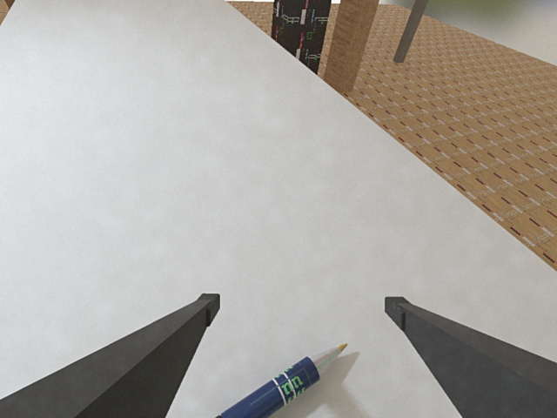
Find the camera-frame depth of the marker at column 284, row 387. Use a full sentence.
Relative to the camera, the marker at column 284, row 387 sits at a depth of 0.16 m.
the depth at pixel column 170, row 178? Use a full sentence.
Measured from the camera, pixel column 170, row 178 is 0.29 m away.
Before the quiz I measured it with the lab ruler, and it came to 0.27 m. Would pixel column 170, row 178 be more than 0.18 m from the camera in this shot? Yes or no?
Yes
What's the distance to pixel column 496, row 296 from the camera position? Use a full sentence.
Along the camera's viewing axis, pixel column 496, row 296 is 0.217 m out.
